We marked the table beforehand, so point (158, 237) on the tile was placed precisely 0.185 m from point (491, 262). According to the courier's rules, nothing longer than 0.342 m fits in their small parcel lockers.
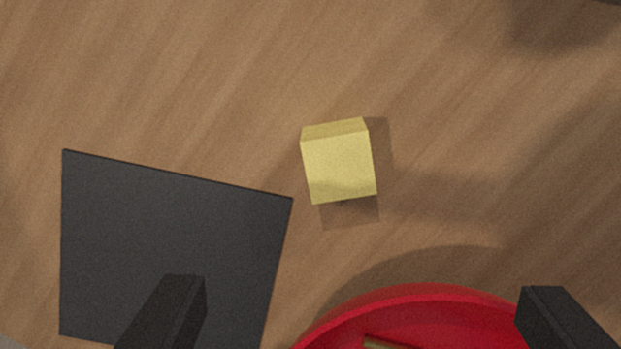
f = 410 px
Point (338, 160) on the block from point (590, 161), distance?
0.132 m
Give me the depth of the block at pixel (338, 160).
0.179 m
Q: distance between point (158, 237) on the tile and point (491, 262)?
0.185 m
